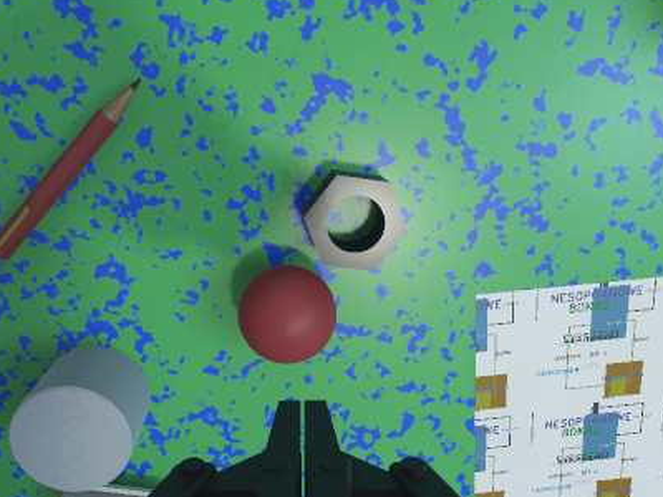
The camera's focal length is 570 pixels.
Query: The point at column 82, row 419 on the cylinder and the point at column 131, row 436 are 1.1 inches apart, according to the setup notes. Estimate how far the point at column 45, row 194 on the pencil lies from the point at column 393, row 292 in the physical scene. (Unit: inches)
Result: 8.2
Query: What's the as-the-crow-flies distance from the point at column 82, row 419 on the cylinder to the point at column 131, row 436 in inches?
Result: 1.1
